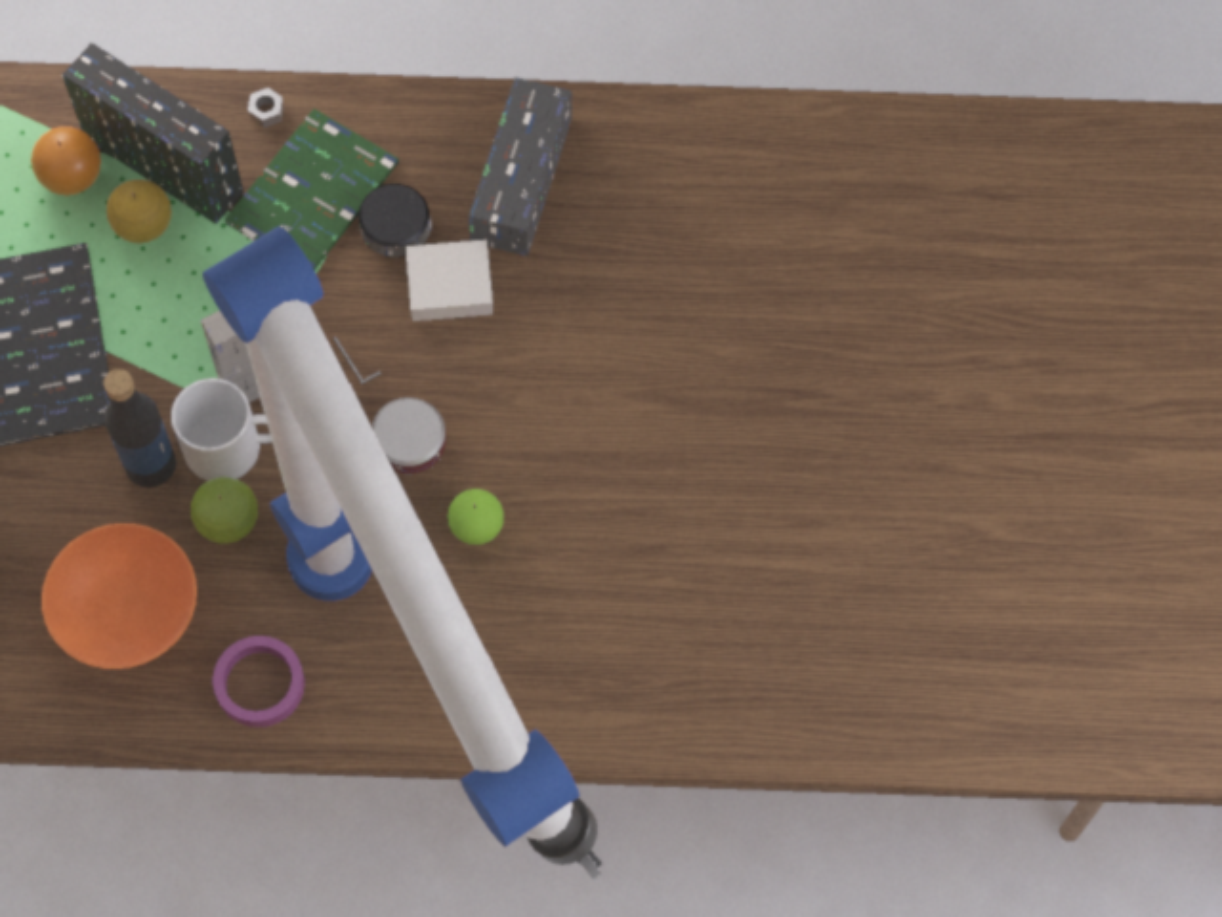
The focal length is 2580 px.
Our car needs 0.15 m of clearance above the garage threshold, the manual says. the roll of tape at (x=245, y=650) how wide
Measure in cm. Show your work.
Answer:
Depth ≈ 285.6 cm
Edge pixels: (214, 682), (302, 682)
Span in pixels = 302 - 214 = 88 px
Actual span = depth * span in pixels / focal length = 285.6 * 88 / 2580 = 9.7 cm
